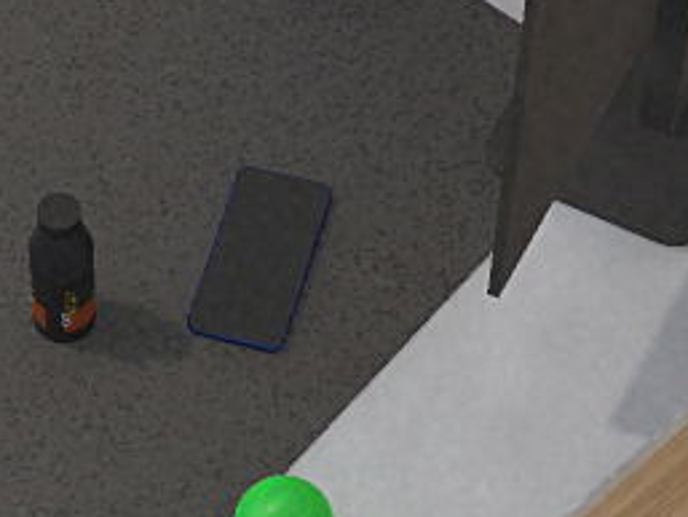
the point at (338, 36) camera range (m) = 2.7
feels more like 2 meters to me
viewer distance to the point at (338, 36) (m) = 2.7
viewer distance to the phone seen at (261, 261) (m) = 2.6
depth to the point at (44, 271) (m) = 2.5
